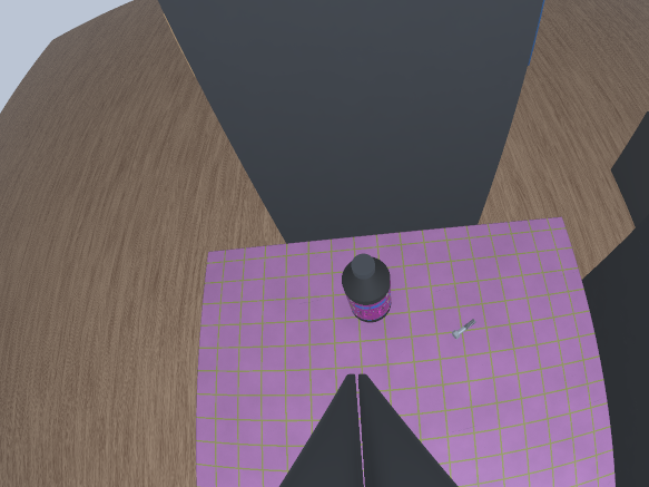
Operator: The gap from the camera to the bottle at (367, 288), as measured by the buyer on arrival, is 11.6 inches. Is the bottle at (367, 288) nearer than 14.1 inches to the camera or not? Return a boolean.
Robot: true
